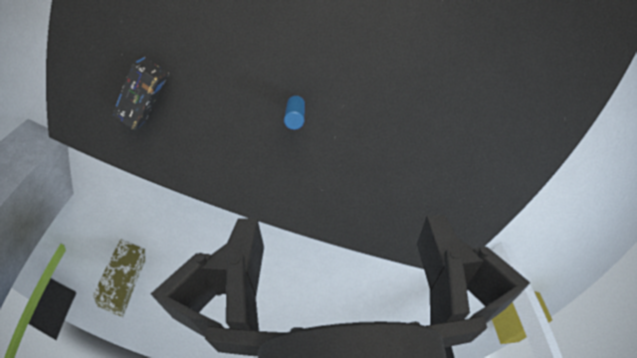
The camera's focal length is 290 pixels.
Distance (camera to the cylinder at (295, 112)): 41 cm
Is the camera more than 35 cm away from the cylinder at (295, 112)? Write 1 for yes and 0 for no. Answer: 1
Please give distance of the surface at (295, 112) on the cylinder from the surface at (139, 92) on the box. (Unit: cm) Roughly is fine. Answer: Straight line: 27 cm.
